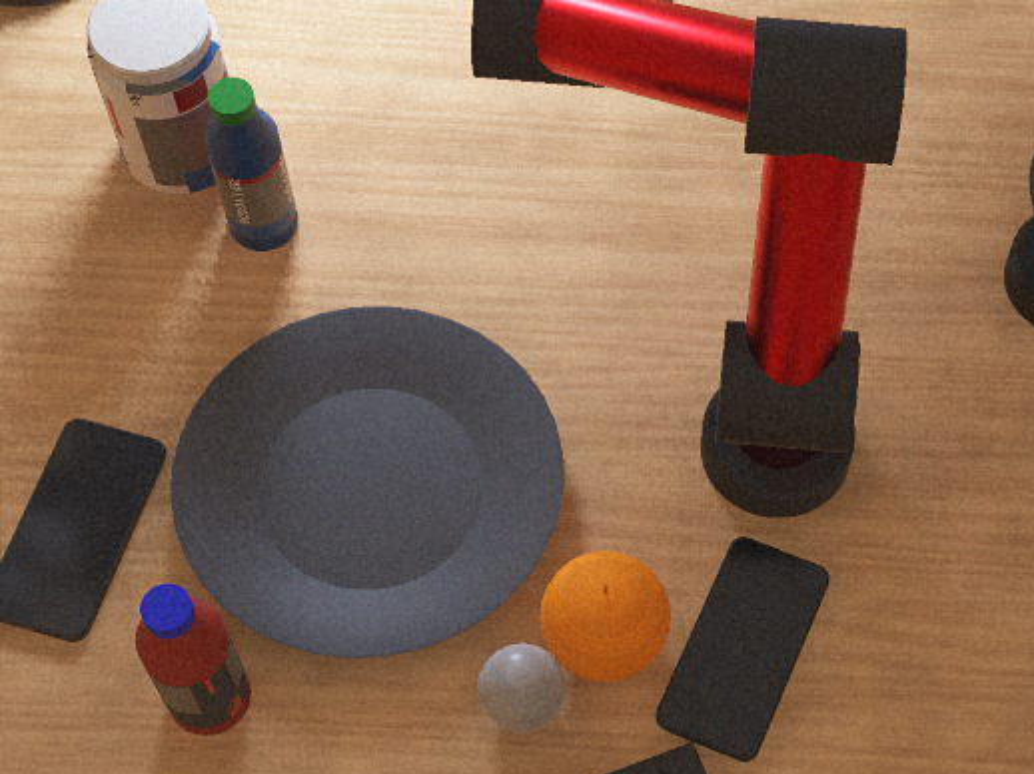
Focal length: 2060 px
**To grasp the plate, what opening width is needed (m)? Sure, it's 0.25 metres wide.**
0.25 metres

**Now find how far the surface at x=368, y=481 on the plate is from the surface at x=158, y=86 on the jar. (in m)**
0.29 metres

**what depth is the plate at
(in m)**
1.34 metres

